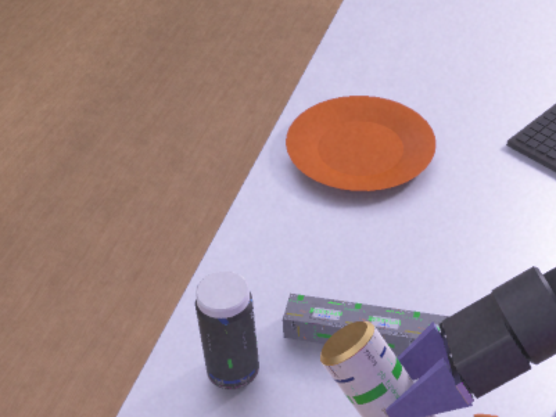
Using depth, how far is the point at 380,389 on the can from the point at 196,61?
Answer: ~260.6 cm
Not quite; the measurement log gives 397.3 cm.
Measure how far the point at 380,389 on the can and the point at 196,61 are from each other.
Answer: 397.3 cm
